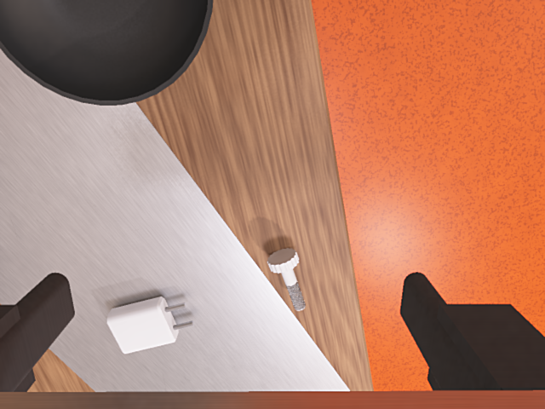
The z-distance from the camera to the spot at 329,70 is 105 cm.
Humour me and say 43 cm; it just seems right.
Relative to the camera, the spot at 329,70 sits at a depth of 105 cm.
